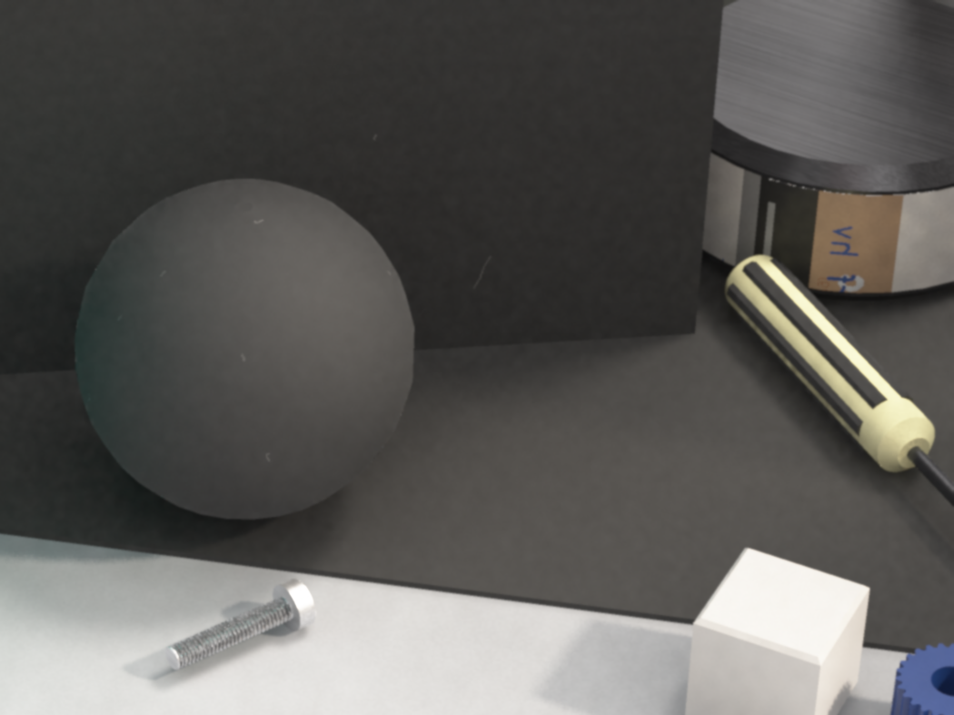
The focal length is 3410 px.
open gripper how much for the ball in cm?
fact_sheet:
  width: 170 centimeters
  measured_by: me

Roughly 6.5 centimeters. The 170 centimeters figure must have the wrong number or unit.

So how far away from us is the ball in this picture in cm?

63.7 centimeters

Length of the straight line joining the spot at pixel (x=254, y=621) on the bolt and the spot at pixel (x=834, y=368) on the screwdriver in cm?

13.9 centimeters

